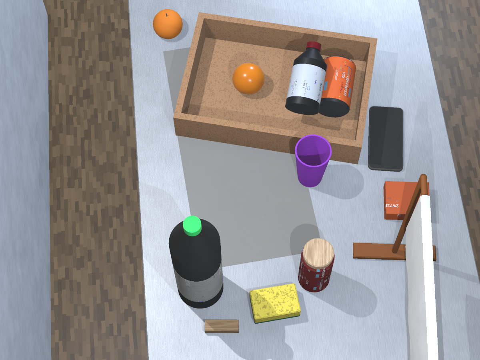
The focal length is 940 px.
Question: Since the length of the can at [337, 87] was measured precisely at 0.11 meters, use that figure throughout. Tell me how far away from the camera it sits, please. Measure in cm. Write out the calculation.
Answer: Real size ≈ 11.0 cm, as given
Edge pixels: (334, 117), (340, 56)
Size in the image = √((340 − 334)² + (117 − 56)²) = 61 px
Distance = focal length × real size / size in the image = 940 × 11.0 / 61 = 169.5 cm
